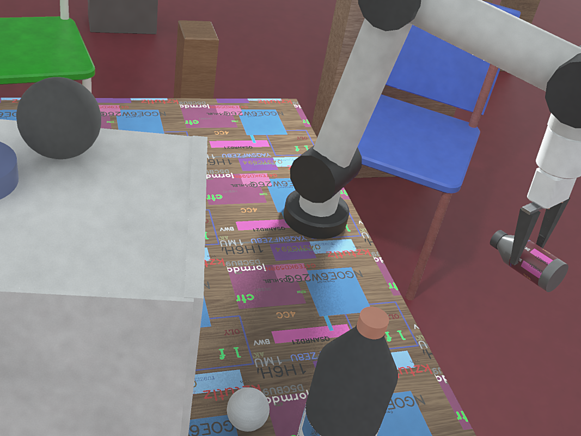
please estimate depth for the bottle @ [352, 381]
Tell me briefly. About 72.6 cm.
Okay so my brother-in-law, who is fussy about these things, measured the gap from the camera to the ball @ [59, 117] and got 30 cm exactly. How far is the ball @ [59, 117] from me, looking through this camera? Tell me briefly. The camera is 30 cm from the ball @ [59, 117].
